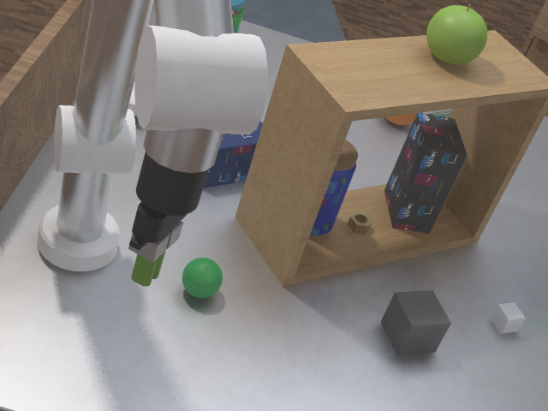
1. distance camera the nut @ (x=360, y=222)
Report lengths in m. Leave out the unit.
1.454
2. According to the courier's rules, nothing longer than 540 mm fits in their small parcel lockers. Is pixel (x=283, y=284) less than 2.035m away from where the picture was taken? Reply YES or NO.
YES
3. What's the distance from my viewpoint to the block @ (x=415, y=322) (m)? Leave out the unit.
1.247
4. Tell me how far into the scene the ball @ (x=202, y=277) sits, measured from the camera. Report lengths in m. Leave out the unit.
1.231
